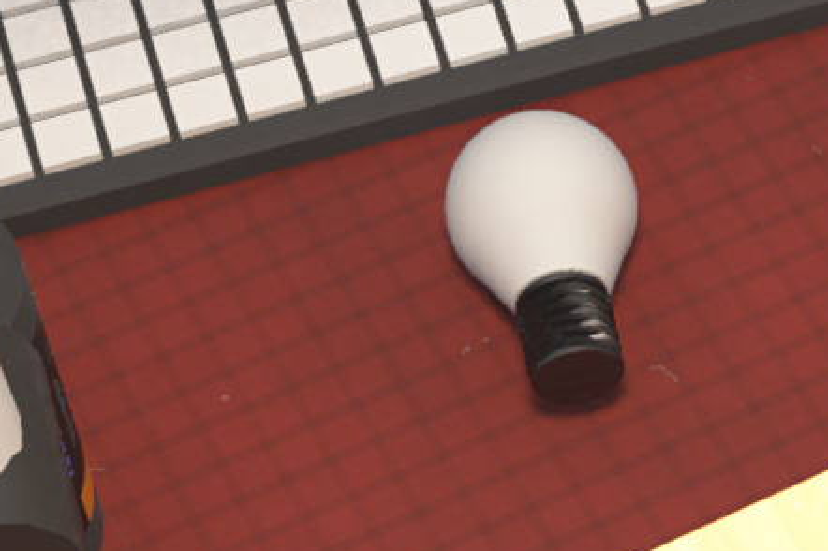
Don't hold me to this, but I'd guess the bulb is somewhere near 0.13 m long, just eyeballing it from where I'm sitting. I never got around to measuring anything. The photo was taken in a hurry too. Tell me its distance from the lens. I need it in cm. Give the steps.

Physical size ≈ 7.8 cm
Edges: (541, 111), (541, 396)
Size in pixels = 396 − 111 = 285 px
Focal length ≈ 5190 px
Depth = focal length × physical size ÷ size in pixels = 5190 × 7.8 ÷ 285 = 142.0 cm
